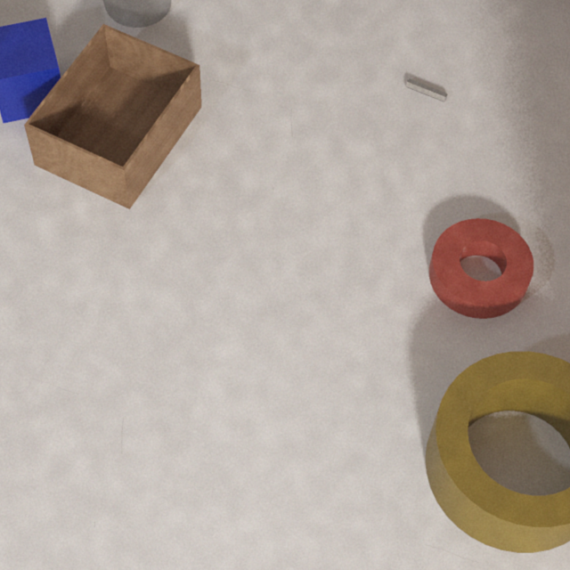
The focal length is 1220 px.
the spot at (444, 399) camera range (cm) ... 74.2
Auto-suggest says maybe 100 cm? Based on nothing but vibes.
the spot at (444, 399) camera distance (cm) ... 74.2
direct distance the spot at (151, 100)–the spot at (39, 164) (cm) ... 9.9
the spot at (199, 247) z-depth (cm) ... 84.8
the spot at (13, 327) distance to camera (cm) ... 81.2
